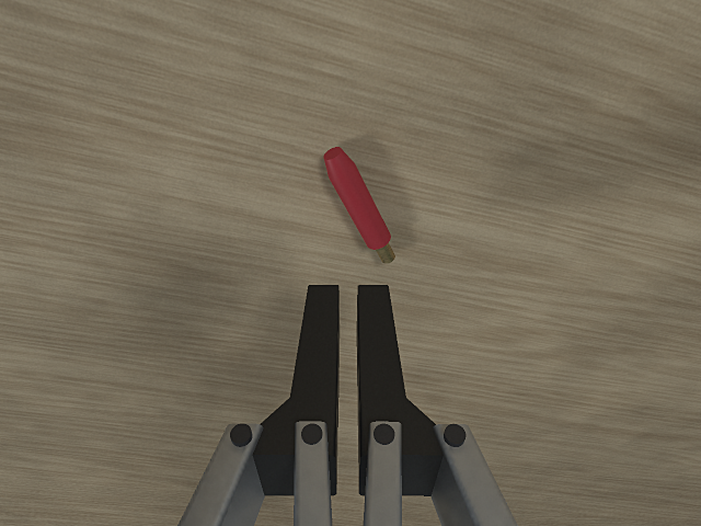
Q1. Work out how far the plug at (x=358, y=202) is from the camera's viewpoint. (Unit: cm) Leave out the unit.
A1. 15.7

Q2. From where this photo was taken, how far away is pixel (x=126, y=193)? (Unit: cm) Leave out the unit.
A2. 16.5

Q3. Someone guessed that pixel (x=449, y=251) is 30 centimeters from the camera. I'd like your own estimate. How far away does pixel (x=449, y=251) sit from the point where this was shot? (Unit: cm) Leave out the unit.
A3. 18.6

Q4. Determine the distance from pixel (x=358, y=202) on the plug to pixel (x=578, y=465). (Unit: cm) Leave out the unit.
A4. 28

